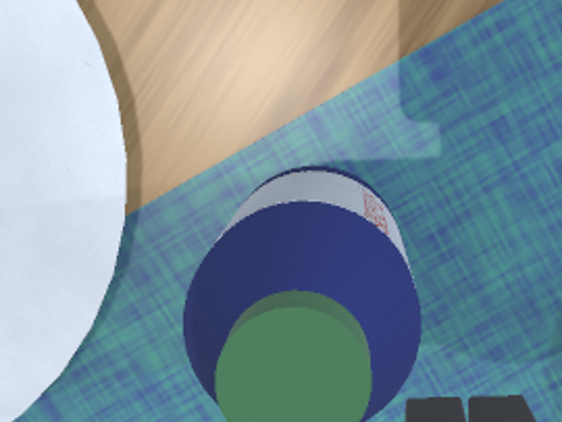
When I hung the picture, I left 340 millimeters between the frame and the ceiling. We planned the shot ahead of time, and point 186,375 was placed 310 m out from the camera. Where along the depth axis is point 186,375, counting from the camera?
About 312 millimeters, going by the photo. Is 310 m a typo?
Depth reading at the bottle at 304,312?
about 177 millimeters
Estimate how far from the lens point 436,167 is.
about 295 millimeters
